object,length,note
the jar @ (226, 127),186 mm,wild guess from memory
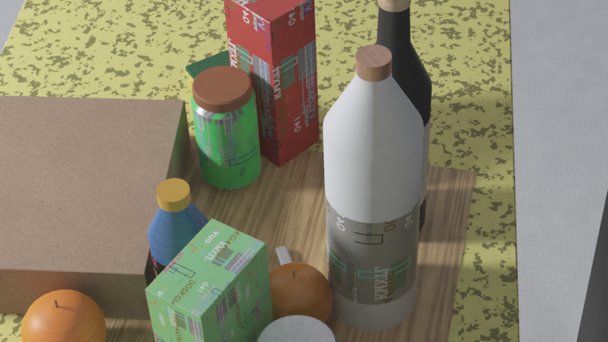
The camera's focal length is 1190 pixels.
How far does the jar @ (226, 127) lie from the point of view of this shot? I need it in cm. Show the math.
Actual size ≈ 13.8 cm
Opposite edges: (220, 66), (231, 189)
Apparent size = √((231 - 220)² + (189 - 66)²) = 123 px
Depth = focal length · actual size / apparent size = 1190 · 13.8 / 123 = 133.5 cm
